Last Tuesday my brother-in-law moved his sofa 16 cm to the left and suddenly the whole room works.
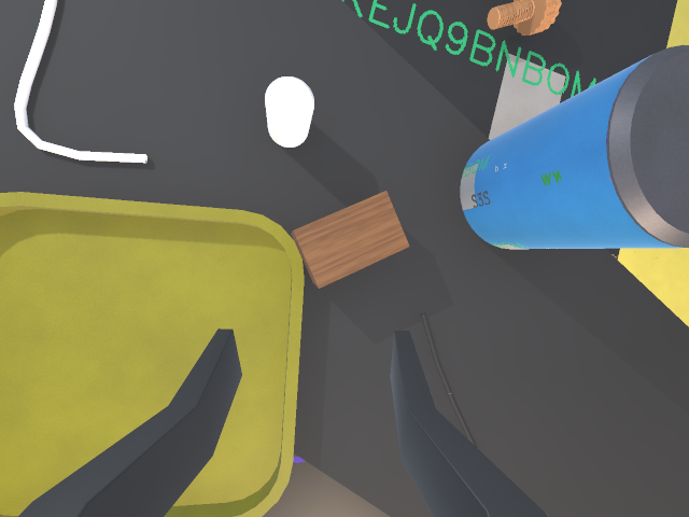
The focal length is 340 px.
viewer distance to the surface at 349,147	21 cm
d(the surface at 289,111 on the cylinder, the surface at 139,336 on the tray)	14 cm
